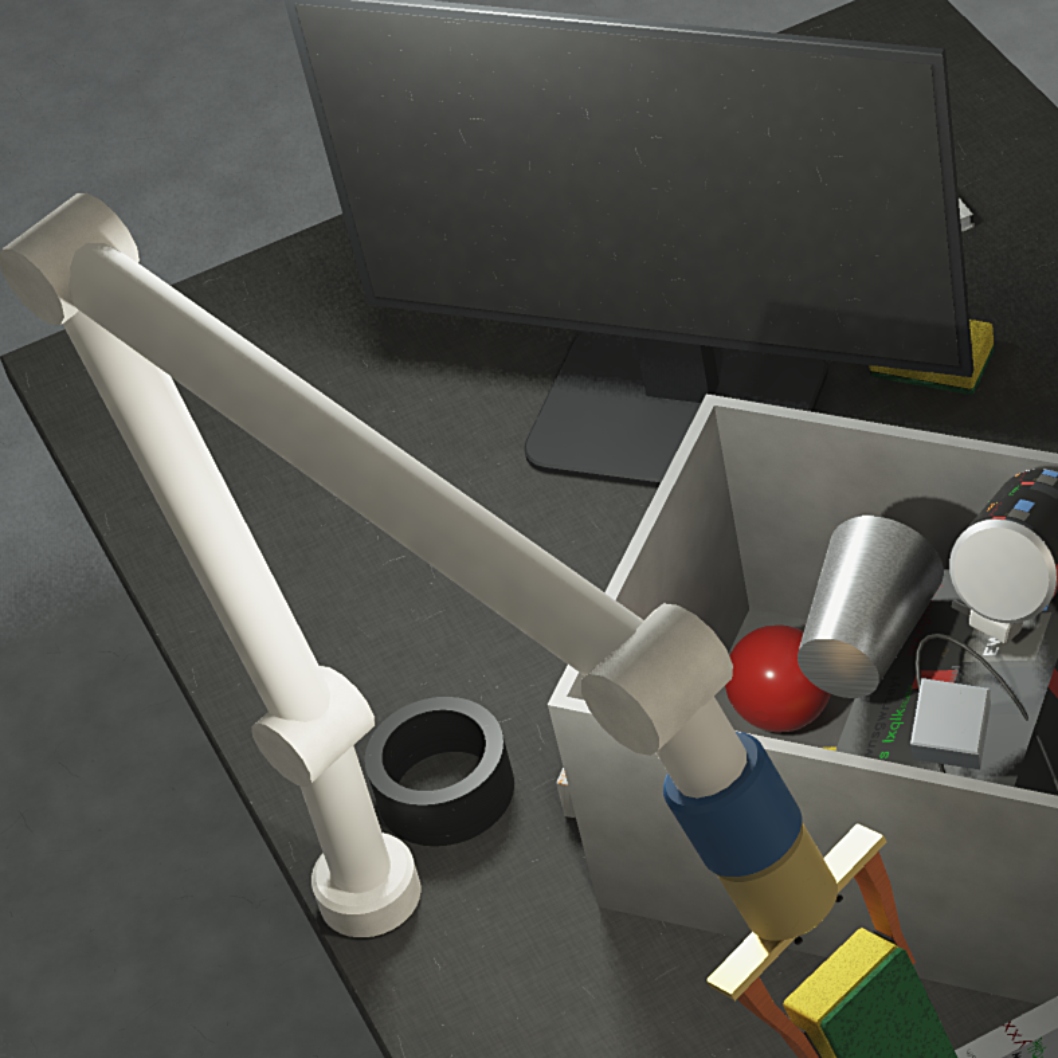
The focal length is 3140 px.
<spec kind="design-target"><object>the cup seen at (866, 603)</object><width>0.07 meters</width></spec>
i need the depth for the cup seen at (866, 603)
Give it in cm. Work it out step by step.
Actual size ≈ 7.2 cm
Edge pixels: (819, 579), (908, 635)
Apparent size = √((908 - 819)² + (635 - 579)²) = 105 px
Distance = focal length × actual size / apparent size = 3140 × 7.2 / 105 = 215.3 cm
